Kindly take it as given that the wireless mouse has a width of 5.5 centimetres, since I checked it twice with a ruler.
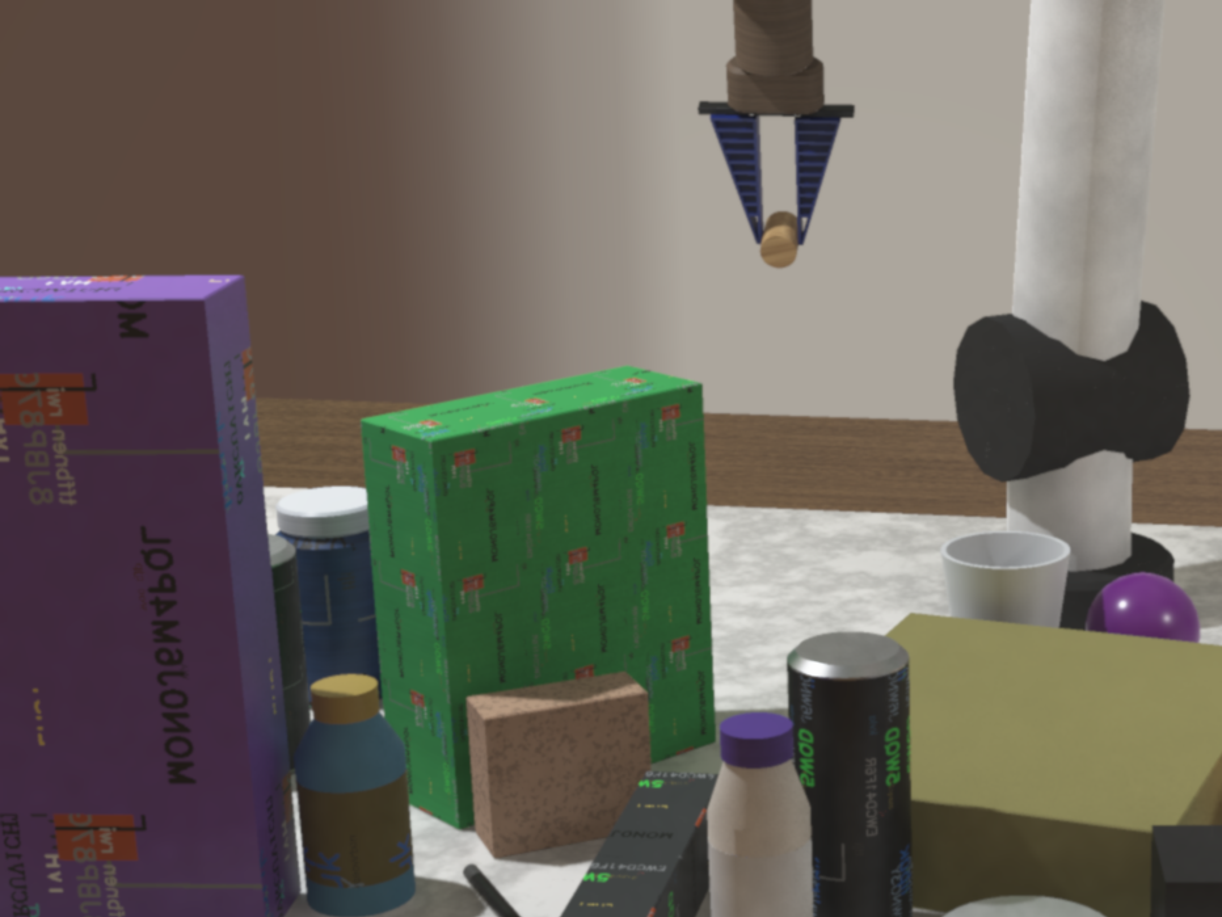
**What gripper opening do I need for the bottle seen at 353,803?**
approx. 4.9 centimetres

